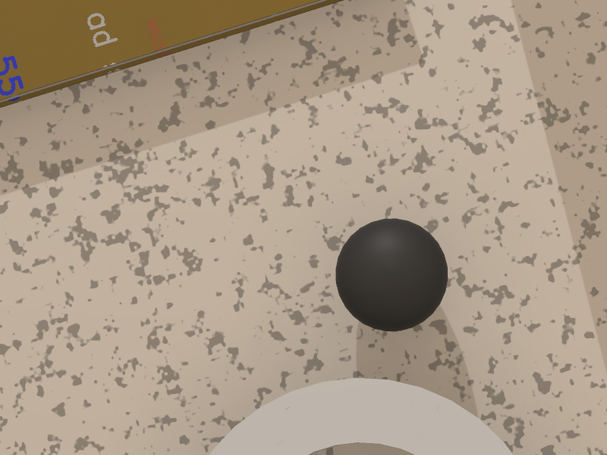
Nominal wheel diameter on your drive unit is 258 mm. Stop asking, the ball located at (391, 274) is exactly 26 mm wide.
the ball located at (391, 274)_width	26 mm
